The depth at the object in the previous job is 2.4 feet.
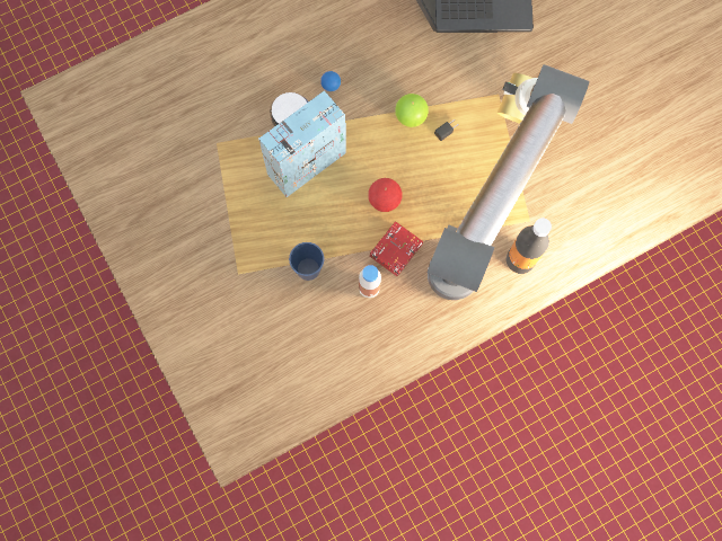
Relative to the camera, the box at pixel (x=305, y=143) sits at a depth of 6 feet.
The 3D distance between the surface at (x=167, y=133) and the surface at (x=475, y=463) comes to 4 feet.
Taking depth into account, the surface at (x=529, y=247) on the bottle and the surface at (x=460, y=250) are 1 foot apart.
